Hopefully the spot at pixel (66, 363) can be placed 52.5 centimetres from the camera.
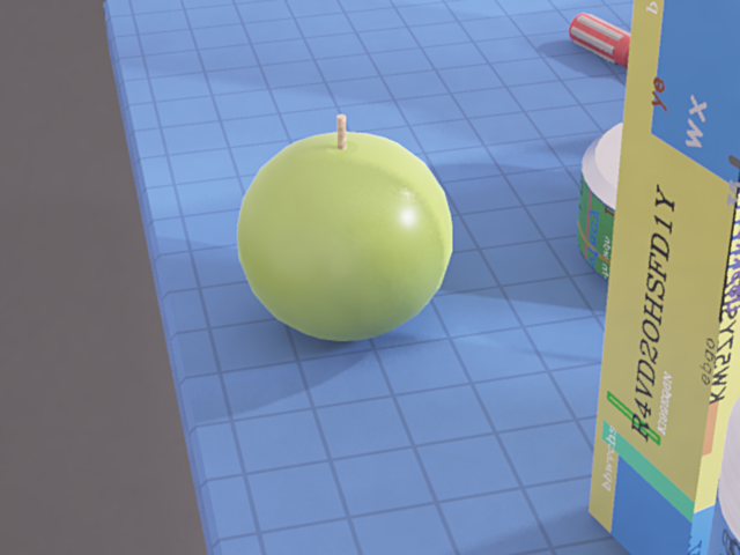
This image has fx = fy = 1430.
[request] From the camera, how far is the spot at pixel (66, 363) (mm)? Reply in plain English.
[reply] Approximately 1850 mm.
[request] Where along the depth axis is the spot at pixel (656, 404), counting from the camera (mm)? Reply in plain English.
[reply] Looks like 329 mm.
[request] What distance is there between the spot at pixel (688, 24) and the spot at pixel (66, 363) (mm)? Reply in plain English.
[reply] Around 1642 mm, point to point.
